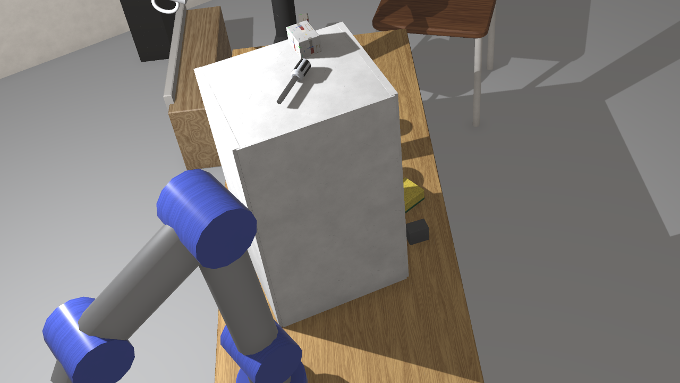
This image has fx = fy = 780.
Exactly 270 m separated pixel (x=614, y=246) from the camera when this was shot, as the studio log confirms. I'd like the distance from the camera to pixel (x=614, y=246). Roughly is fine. About 269 cm, going by the photo. Is 270 m a typo?
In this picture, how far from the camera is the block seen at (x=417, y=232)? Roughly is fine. Approximately 179 cm.
